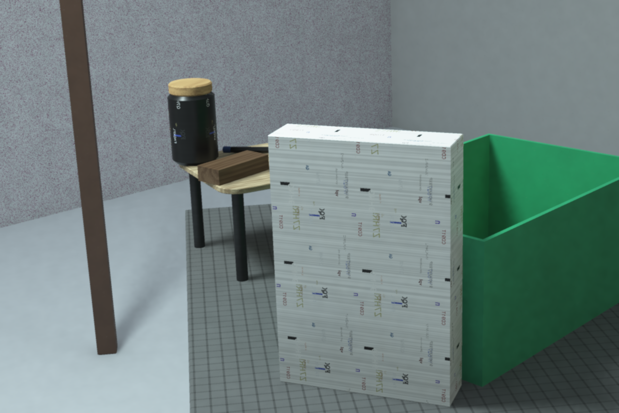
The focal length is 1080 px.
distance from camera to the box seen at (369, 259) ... 1126 mm
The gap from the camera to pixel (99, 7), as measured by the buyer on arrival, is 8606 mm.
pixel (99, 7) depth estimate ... 8606 mm
